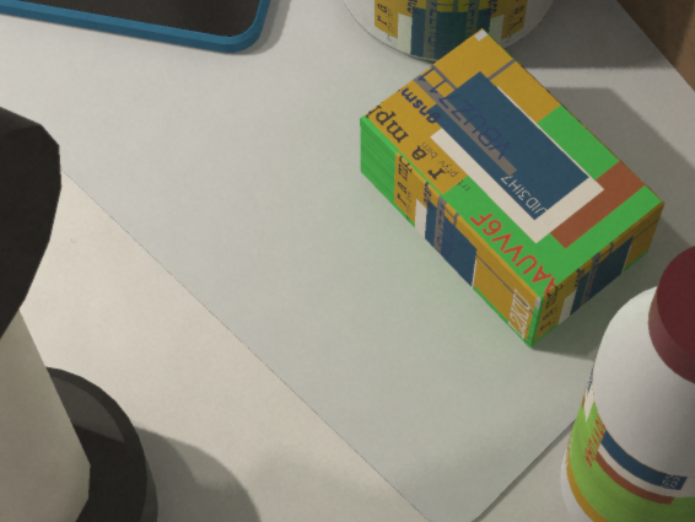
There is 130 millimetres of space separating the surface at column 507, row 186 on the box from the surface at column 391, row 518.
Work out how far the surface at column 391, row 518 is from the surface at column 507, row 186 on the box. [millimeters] 130
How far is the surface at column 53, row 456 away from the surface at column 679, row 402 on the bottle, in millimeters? 192
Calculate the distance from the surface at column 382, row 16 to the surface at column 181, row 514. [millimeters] 215
